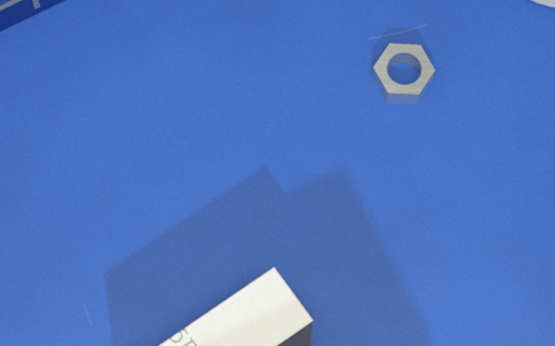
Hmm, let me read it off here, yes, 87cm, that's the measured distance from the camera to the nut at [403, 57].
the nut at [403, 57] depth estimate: 87cm
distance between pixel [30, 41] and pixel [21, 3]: 2cm
